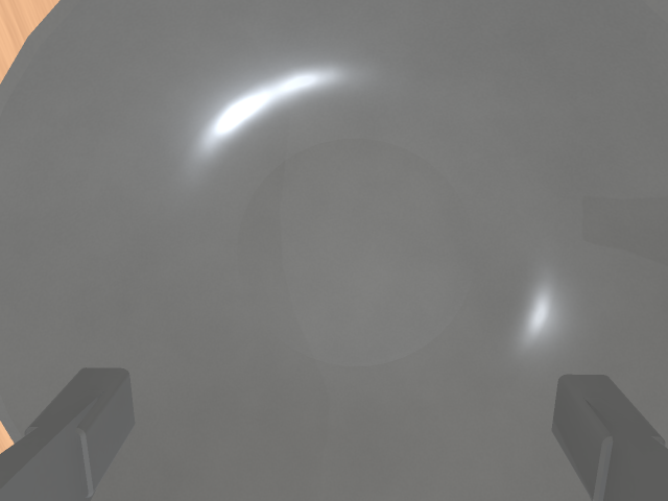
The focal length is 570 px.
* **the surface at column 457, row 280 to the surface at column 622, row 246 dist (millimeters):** 51
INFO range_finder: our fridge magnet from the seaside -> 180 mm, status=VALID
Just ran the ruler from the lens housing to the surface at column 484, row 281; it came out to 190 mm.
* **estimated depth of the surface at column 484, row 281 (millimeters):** 190
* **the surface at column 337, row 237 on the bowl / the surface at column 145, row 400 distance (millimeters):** 80
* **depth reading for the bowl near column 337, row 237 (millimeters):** 189
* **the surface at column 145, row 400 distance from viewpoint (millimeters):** 181
